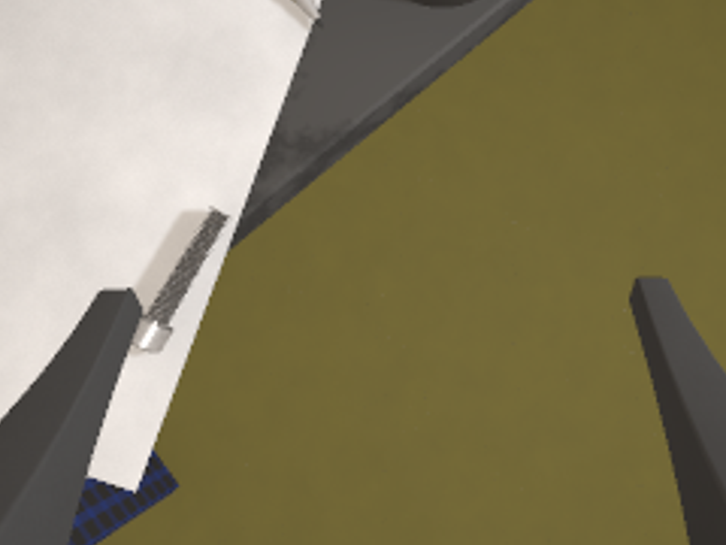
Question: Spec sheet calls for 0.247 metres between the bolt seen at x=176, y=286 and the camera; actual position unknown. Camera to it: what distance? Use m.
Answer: approximately 0.27 metres

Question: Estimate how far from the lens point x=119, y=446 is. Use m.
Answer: approximately 0.28 metres

